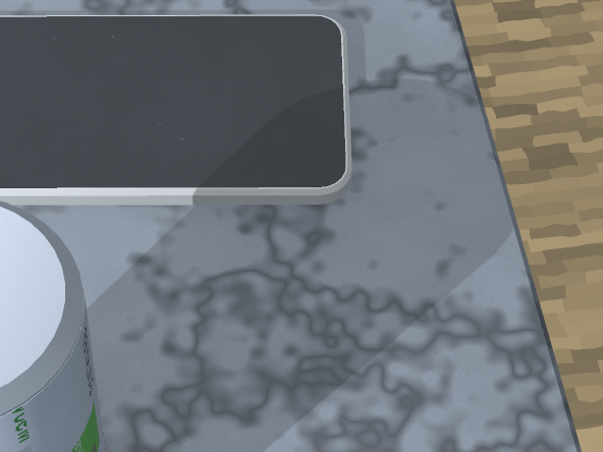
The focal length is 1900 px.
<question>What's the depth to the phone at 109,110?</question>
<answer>~0.621 m</answer>
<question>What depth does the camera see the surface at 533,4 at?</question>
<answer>~1.83 m</answer>
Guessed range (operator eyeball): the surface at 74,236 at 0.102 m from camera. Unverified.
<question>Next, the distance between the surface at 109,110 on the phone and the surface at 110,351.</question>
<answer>~0.088 m</answer>
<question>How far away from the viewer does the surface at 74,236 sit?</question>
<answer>~0.601 m</answer>
